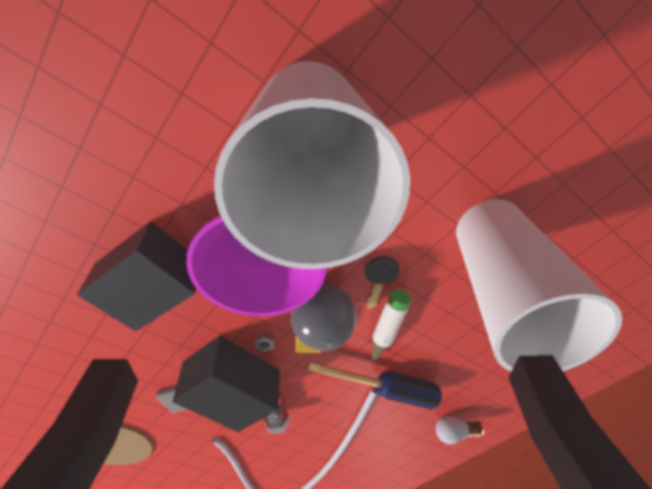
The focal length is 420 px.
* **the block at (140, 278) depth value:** 28.4 centimetres
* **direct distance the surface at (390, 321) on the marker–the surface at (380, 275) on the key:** 4.2 centimetres
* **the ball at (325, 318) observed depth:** 30.4 centimetres
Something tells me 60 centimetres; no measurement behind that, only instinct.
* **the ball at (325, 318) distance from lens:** 30.4 centimetres
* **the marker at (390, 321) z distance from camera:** 35 centimetres
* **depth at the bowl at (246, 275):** 32.1 centimetres
